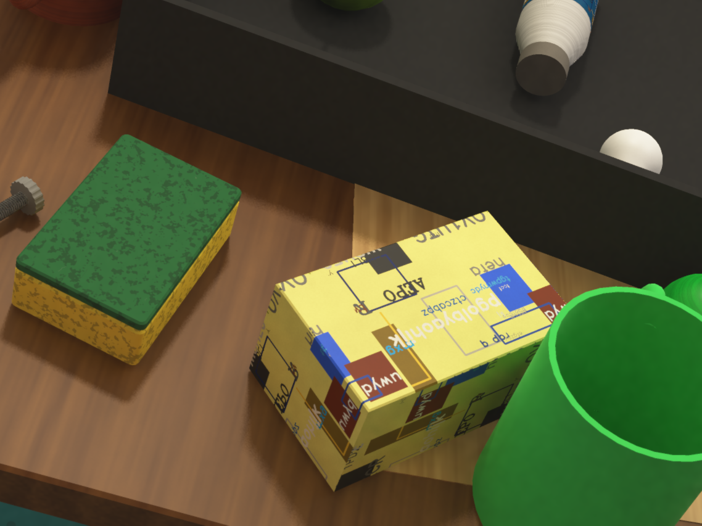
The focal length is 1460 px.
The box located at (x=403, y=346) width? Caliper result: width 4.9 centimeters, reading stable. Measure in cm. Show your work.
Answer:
True span ~ 4.9 cm (from the question)
Answer: 4.9 cm
